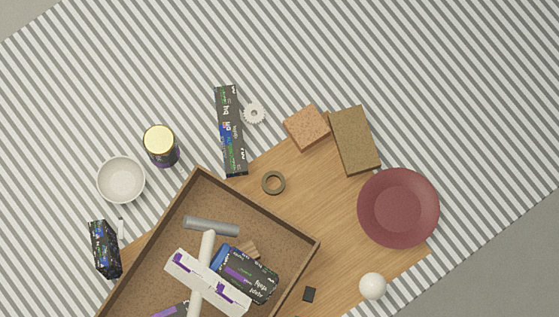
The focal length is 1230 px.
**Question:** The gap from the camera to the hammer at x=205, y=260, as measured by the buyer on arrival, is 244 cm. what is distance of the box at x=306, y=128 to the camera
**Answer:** About 258 cm.

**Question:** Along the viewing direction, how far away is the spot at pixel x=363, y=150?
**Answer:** About 258 cm.

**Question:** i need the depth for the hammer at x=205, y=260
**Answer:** 244 cm.

